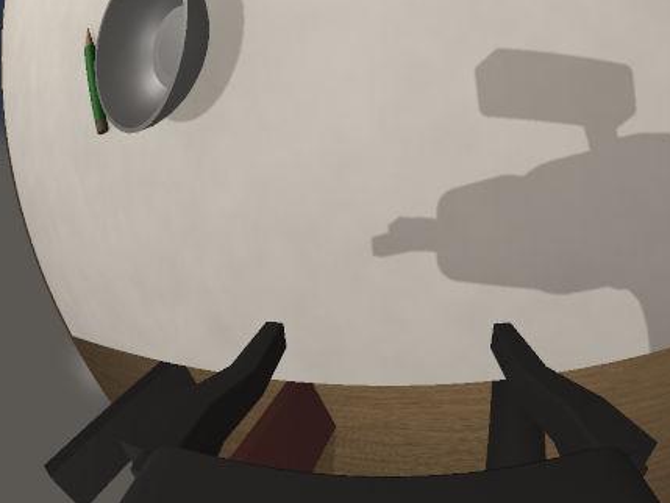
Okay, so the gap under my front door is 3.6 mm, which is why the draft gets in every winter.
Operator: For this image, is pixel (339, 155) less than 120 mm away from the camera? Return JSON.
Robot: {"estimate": false}
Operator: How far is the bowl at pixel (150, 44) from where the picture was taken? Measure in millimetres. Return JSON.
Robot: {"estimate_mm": 185}
